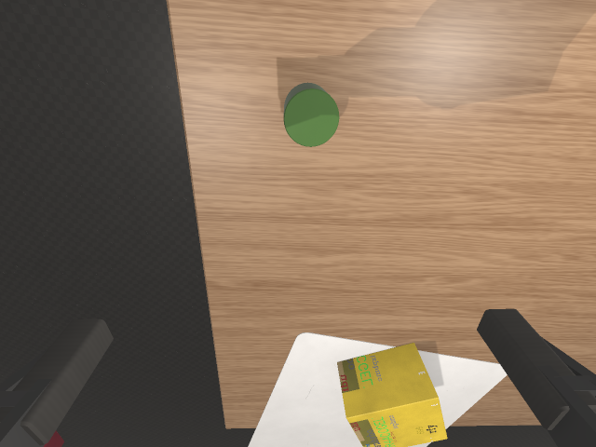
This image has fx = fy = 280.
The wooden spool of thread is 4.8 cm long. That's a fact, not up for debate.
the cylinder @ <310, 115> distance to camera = 18.9 cm
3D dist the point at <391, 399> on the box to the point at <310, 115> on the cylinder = 33.4 cm
